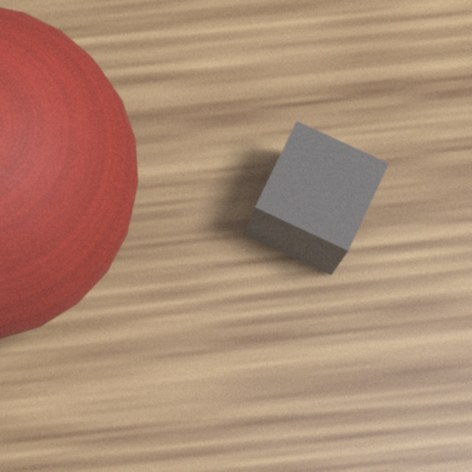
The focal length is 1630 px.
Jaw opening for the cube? 2.6 cm
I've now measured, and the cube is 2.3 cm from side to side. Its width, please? 2.3 cm
